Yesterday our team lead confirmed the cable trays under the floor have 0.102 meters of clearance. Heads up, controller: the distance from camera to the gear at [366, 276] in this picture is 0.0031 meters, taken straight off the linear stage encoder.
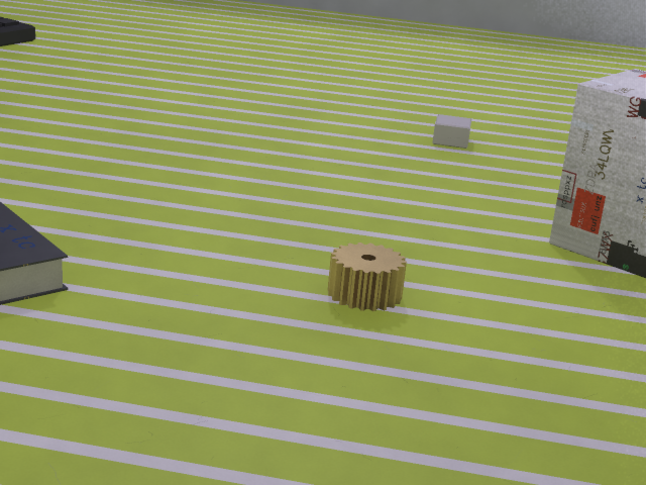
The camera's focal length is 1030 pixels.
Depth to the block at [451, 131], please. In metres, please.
About 0.712 meters
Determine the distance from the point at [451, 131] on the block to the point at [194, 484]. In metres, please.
About 0.426 meters
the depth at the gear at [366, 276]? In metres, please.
That 0.0031 meters doesn't fit this picture. I'd estimate 0.46 meters.
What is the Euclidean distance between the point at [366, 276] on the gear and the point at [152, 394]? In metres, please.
About 0.119 meters
